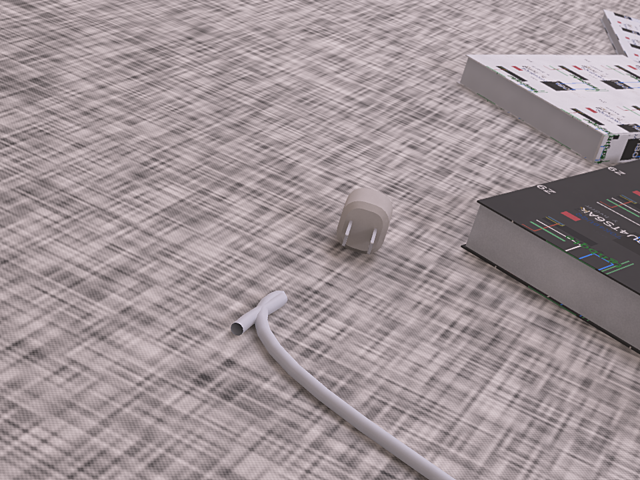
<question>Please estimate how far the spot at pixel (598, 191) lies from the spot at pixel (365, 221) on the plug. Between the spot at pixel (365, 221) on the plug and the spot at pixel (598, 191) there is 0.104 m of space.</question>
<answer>0.104 m</answer>
